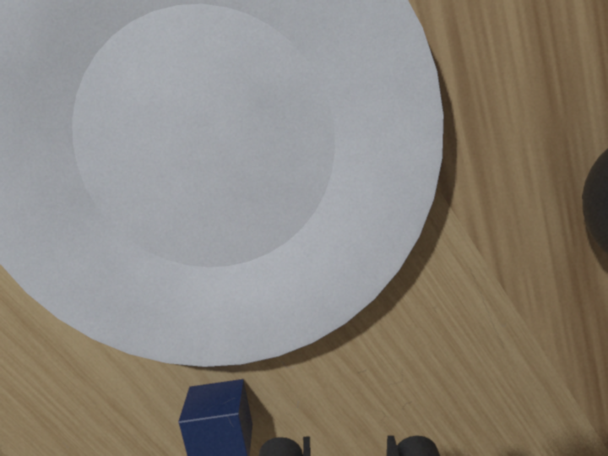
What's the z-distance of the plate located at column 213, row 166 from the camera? Approx. 9 inches
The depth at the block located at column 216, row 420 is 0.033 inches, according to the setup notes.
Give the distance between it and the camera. That 0.033 inches doesn't fit this picture. I'd estimate 9.4 inches.
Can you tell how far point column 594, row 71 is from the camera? Approx. 8.9 inches
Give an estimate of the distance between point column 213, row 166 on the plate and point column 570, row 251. Approx. 7.1 inches
